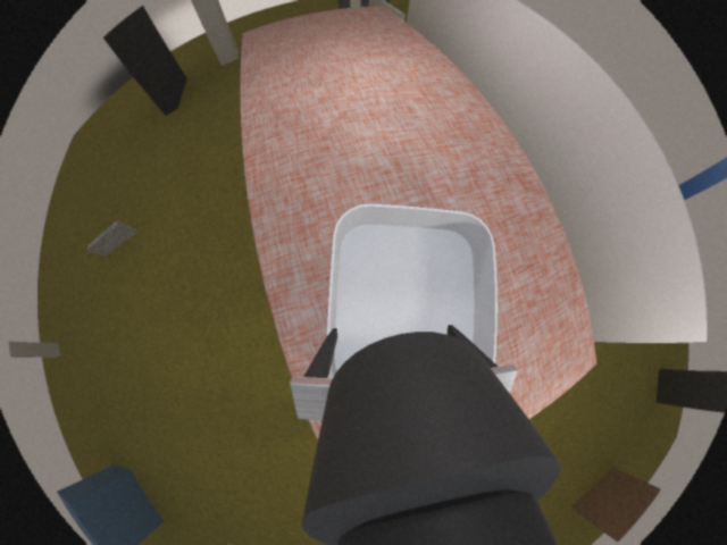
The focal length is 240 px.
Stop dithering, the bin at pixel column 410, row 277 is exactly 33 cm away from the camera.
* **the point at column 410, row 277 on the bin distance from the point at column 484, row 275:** 10.3 cm
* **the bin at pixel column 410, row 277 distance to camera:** 33 cm
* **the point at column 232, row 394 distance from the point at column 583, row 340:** 130.5 cm
